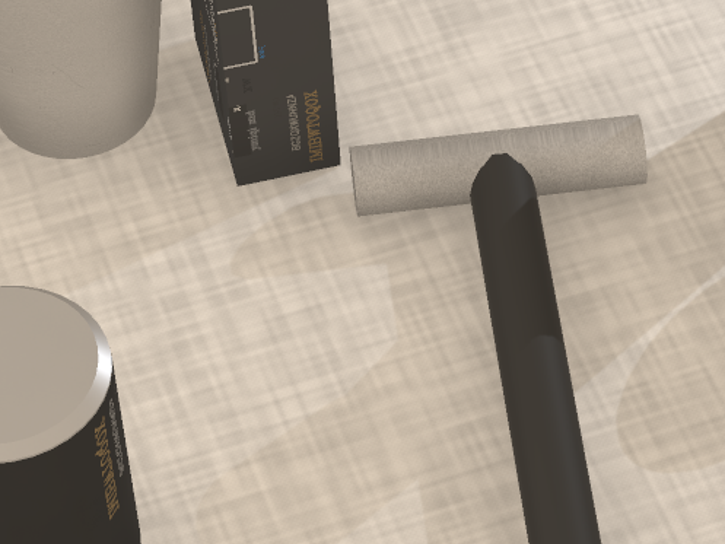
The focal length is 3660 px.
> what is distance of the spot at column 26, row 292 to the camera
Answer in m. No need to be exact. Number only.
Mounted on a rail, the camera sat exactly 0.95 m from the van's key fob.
1.2
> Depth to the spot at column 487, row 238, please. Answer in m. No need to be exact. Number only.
1.3
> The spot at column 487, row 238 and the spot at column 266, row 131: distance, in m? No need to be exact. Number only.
0.1
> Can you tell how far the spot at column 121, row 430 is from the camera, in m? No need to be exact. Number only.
1.2
